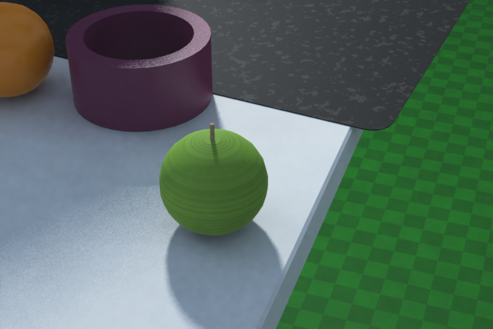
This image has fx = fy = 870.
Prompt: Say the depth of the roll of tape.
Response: 56.1 cm

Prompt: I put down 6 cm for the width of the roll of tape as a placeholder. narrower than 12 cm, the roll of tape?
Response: yes

